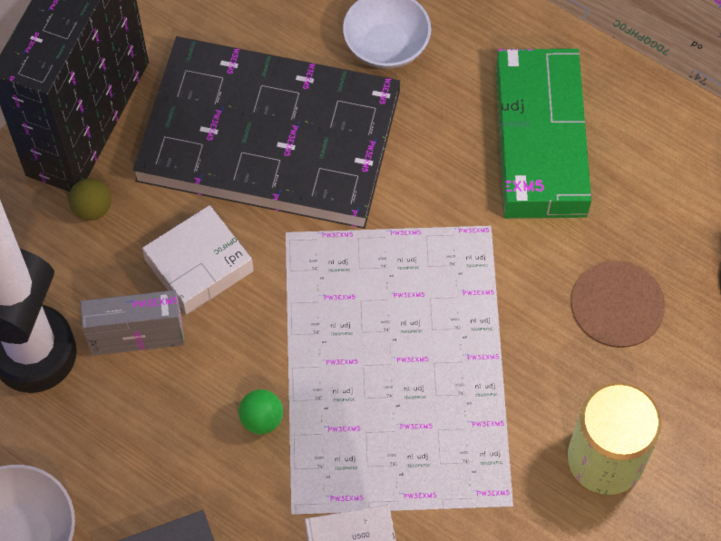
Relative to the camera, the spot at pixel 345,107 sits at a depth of 5.9ft.
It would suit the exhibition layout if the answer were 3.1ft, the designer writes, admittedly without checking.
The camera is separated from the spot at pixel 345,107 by 5.9ft.
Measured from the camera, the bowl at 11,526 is 5.4ft away.
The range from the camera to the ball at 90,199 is 5.7ft.
